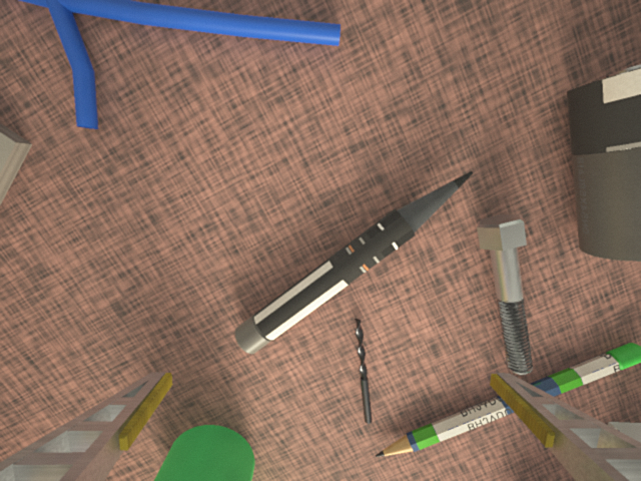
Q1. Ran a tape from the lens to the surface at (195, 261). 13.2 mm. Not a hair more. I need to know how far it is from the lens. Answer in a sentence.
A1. It looks closer to 13.2 cm, so I'd double-check that 13.2 mm.

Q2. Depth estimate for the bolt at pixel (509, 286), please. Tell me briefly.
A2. Looks like 12.3 cm.

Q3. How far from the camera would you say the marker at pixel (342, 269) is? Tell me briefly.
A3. Roughly 12 cm from the viewpoint.

